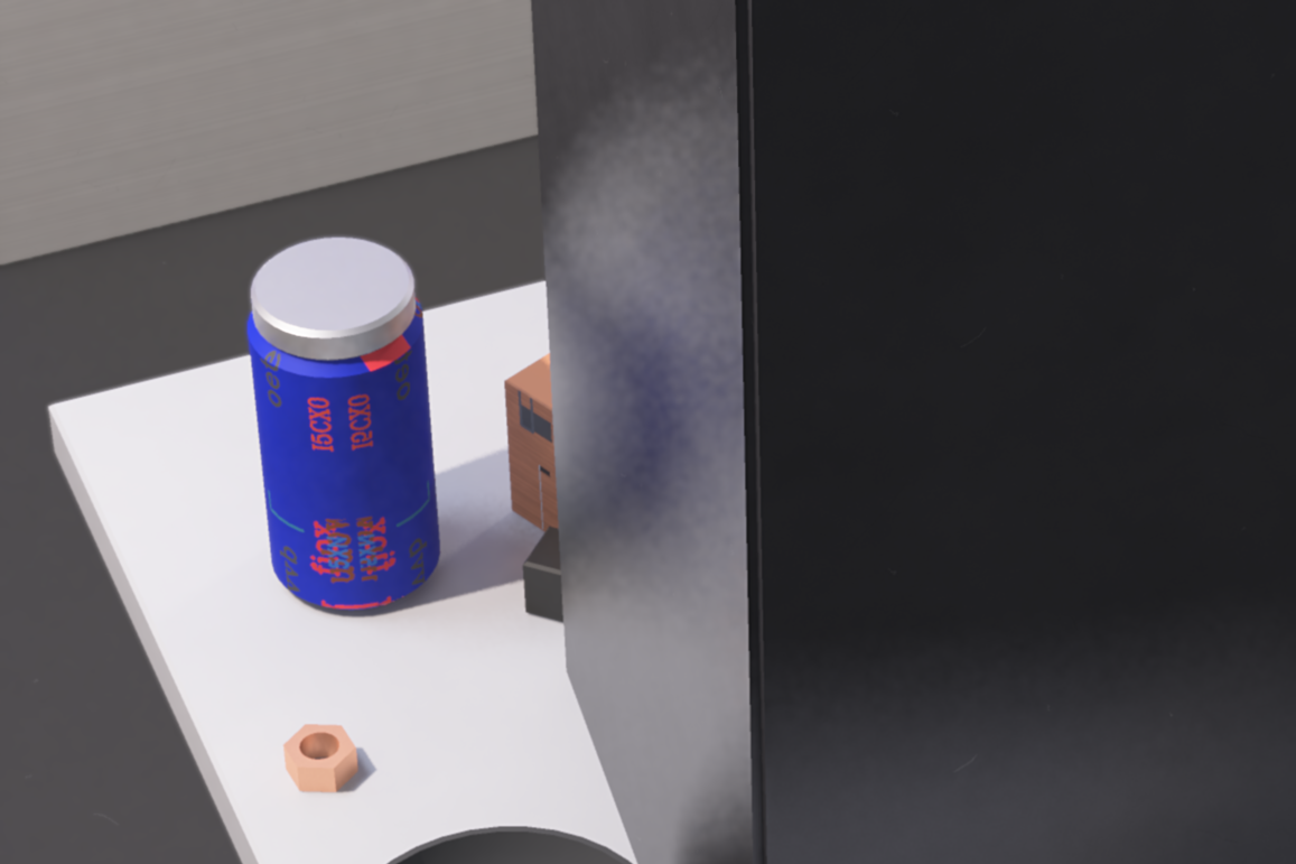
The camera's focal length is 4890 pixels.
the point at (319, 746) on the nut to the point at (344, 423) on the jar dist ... 0.13 metres
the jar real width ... 0.07 metres
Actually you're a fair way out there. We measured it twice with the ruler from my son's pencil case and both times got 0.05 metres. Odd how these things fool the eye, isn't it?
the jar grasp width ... 0.05 metres
